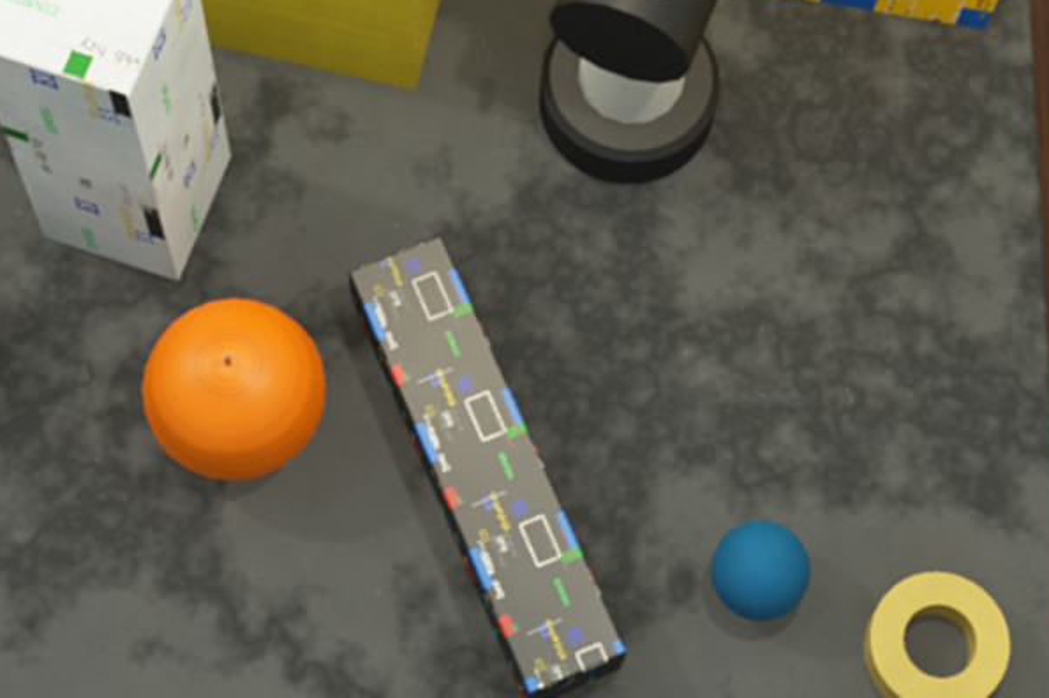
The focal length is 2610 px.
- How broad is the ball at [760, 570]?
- Around 4.2 cm.
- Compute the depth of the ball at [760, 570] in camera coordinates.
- Around 110 cm.
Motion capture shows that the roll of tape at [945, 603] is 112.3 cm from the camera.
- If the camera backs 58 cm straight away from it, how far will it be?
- 170.3 cm.
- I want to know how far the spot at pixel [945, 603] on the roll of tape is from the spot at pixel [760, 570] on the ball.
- Around 8.6 cm.
